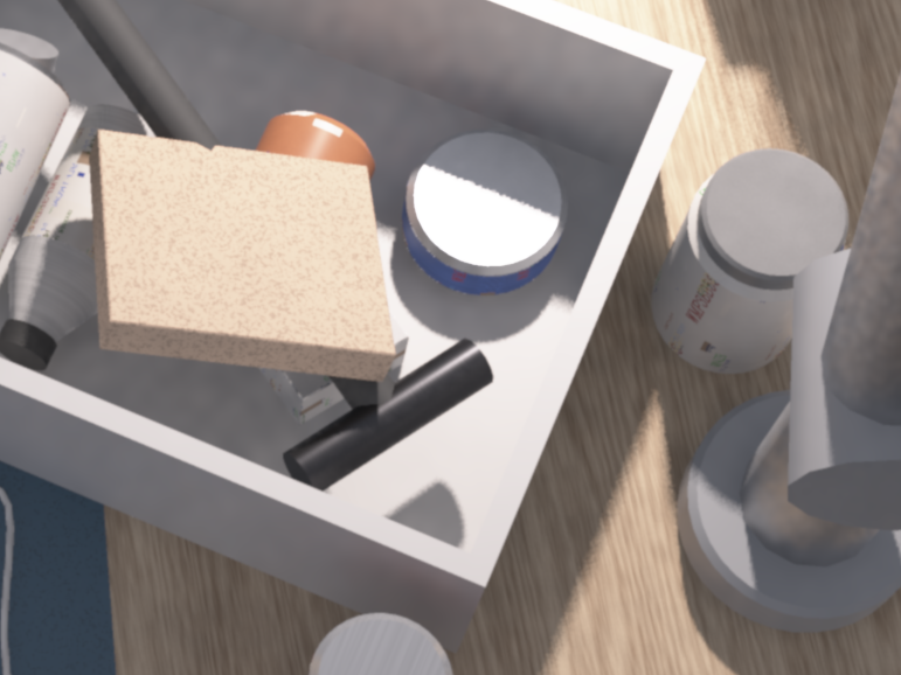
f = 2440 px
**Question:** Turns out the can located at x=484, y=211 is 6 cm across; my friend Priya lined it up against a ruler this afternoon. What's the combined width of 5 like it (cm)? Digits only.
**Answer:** 30

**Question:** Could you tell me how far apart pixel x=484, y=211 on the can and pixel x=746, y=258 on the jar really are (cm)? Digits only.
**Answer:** 11.1

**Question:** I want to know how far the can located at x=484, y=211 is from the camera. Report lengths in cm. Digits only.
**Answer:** 92.1

